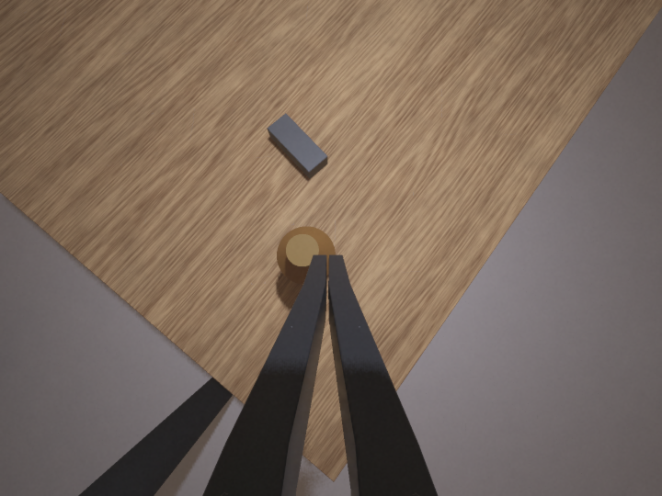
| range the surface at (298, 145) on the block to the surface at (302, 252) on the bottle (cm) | 21.3 |
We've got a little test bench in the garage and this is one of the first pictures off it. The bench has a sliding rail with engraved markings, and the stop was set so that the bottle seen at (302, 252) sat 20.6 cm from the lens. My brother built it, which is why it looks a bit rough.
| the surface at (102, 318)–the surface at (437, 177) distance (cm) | 125.6 |
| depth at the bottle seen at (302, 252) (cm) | 20.6 |
